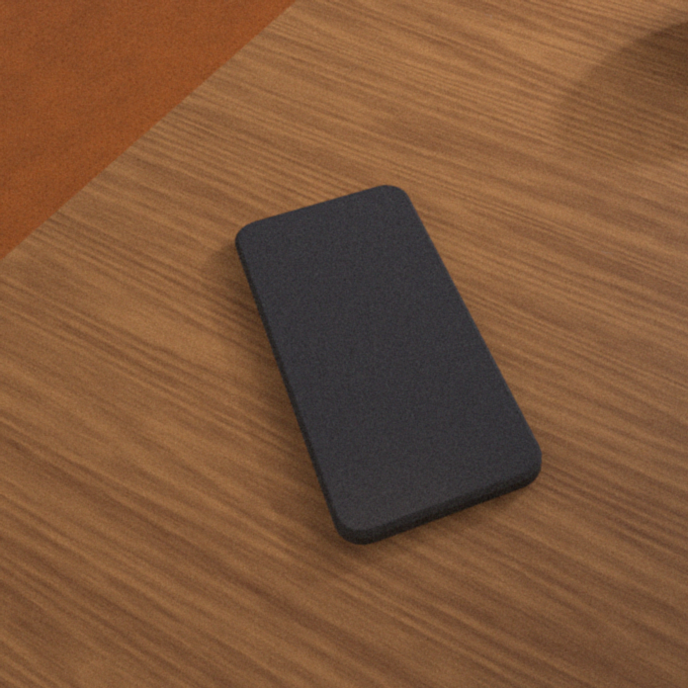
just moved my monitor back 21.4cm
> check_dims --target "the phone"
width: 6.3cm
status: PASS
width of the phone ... 6.3cm.
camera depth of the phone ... 30.1cm.
